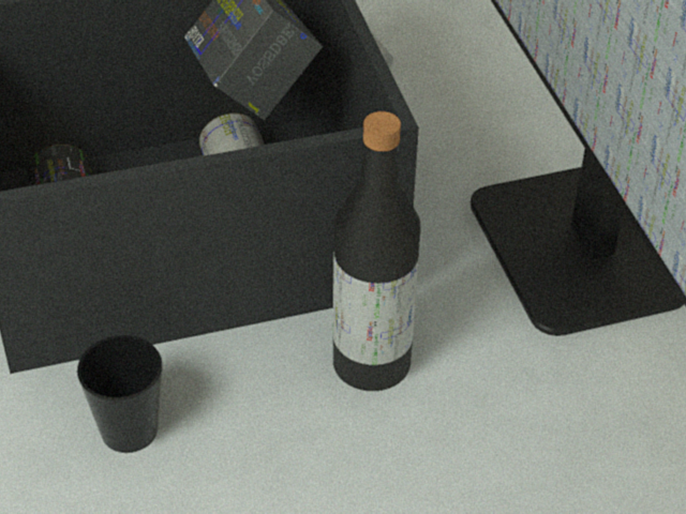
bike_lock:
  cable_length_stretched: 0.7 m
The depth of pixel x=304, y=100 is 1.61 m.
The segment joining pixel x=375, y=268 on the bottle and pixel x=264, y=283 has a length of 0.18 m.
